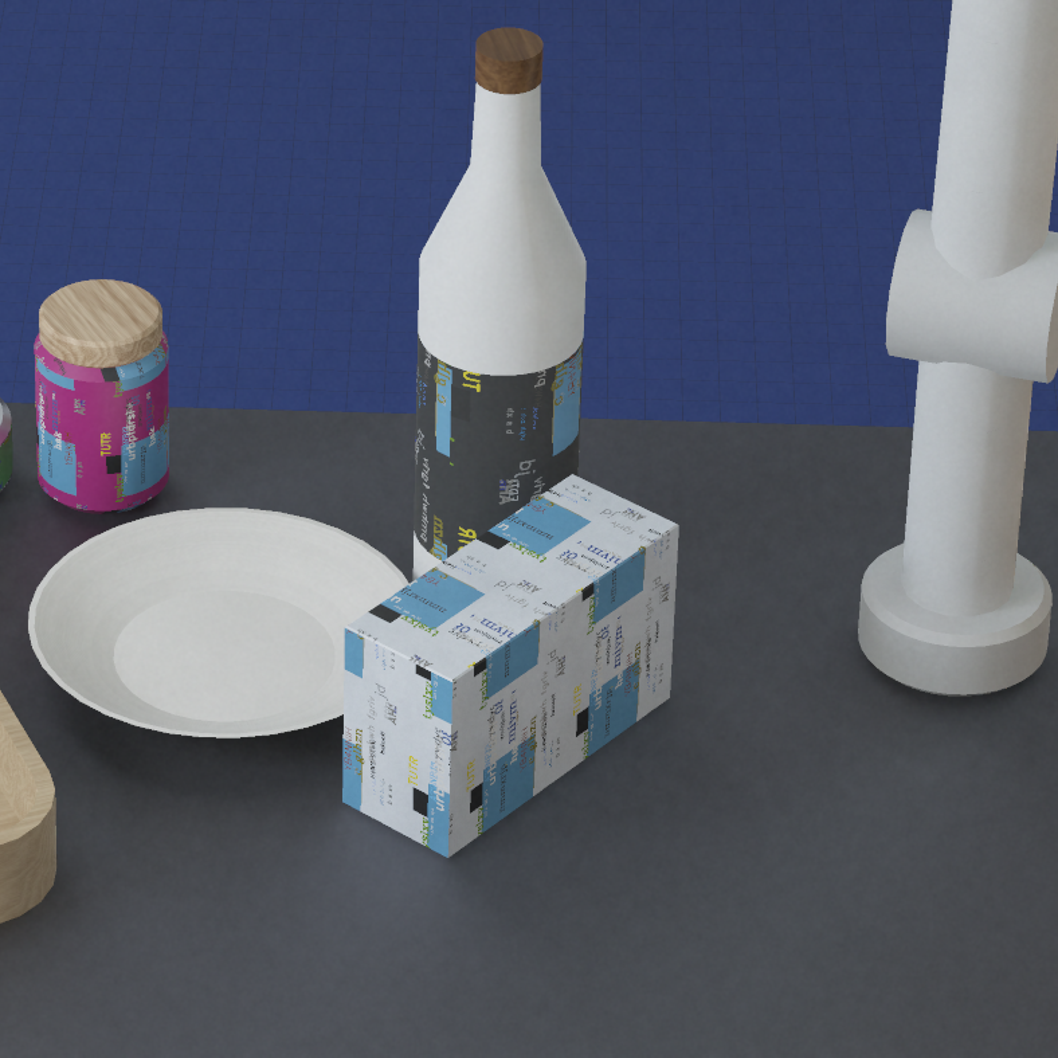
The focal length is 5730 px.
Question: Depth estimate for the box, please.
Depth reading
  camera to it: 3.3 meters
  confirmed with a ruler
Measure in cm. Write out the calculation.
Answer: Depth ≈ 330.0 cm (given)
Answer: 330.0 cm
